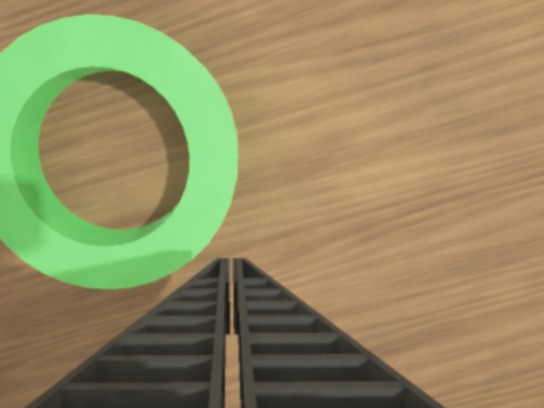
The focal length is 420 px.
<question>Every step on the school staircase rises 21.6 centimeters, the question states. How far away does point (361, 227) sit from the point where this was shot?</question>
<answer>20.6 centimeters</answer>
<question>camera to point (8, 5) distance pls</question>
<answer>17 centimeters</answer>
